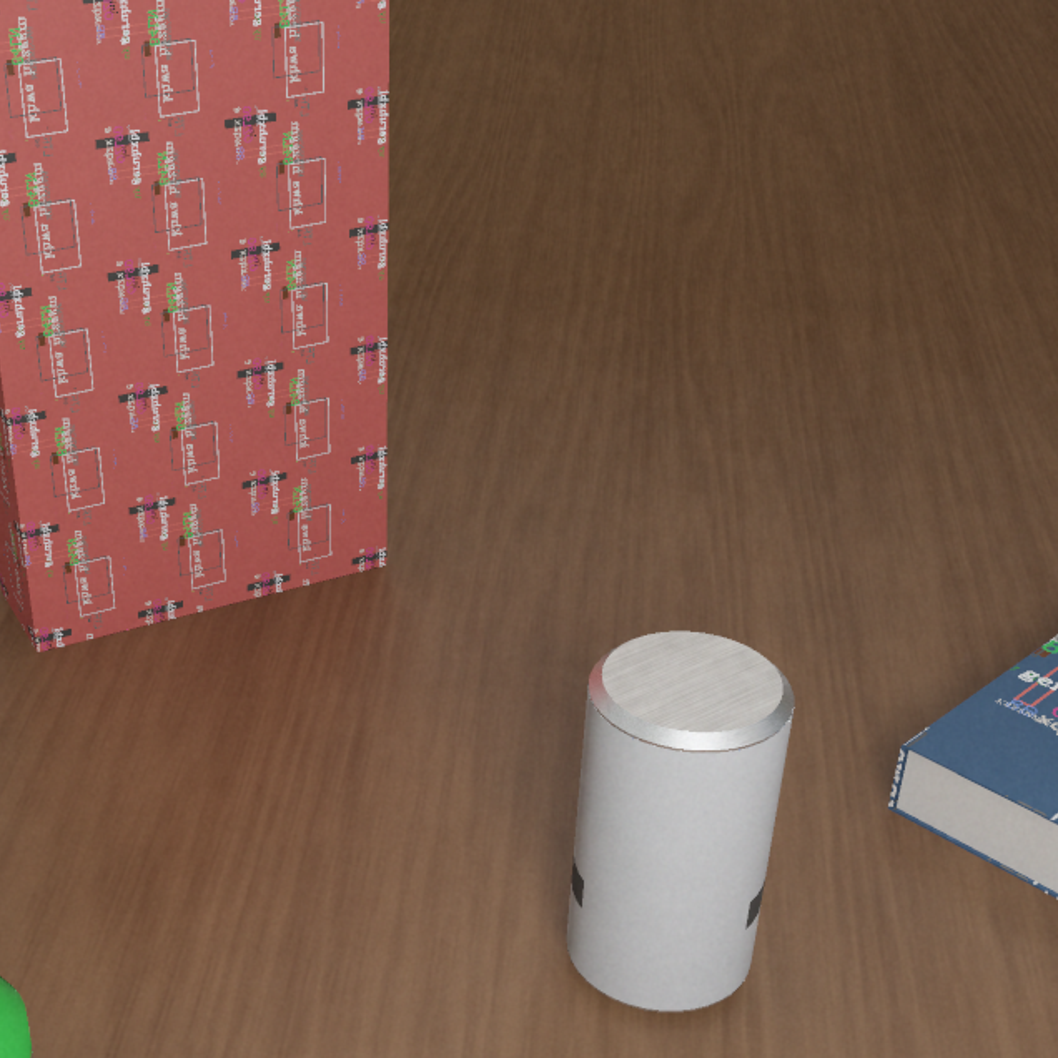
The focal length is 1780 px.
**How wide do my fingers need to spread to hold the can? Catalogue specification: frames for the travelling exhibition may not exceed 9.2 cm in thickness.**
Approximately 6.3 cm.

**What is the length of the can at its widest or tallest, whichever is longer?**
Approximately 13.2 cm.

